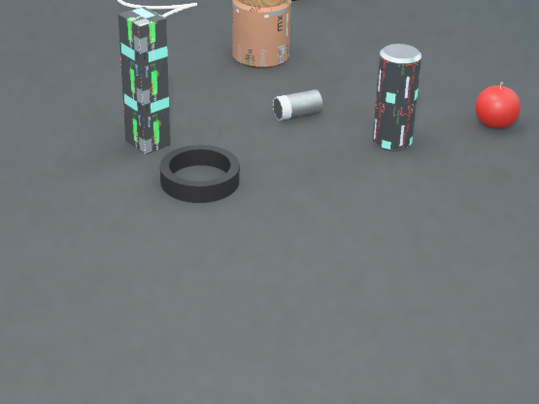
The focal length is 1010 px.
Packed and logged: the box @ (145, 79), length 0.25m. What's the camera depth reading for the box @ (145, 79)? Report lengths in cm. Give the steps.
Actual span ≈ 25.0 cm (from the question)
Edges: (142, 7), (146, 153)
Span in the image = √((146 - 142)² + (153 - 7)²) = 146 px
Distance from the camera = focal length · actual span / span in the image = 1010 · 25.0 / 146 = 172.9 cm
